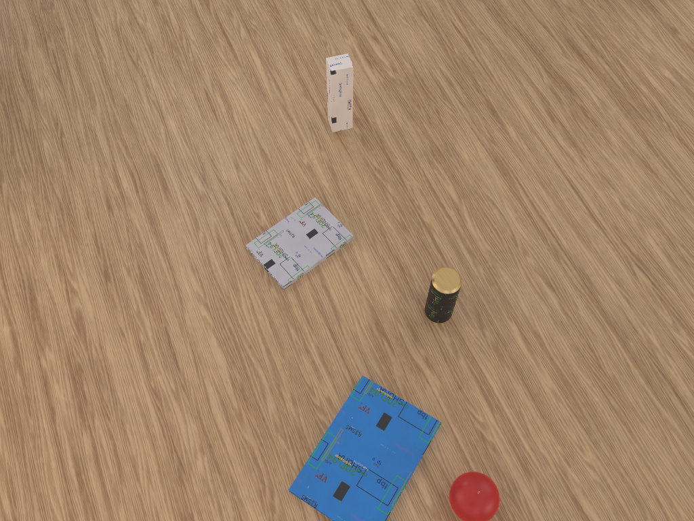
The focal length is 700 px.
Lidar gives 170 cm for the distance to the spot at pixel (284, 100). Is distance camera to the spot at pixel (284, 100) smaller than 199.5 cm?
yes
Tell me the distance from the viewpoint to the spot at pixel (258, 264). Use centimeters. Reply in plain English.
148 cm.
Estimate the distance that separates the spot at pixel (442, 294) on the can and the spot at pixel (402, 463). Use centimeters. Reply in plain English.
31.5 cm
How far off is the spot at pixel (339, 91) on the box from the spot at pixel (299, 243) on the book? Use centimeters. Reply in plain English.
Straight line: 34.7 cm.
